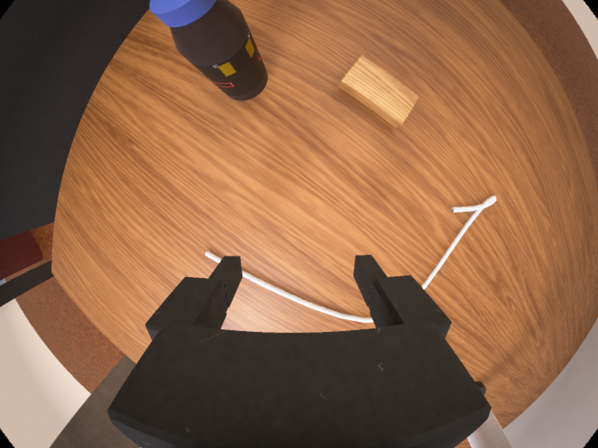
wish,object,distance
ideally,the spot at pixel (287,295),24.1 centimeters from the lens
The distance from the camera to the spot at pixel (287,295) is 20.7 centimeters.
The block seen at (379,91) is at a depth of 15.3 centimeters.
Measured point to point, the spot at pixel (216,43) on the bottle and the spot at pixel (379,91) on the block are 12.8 centimeters apart.
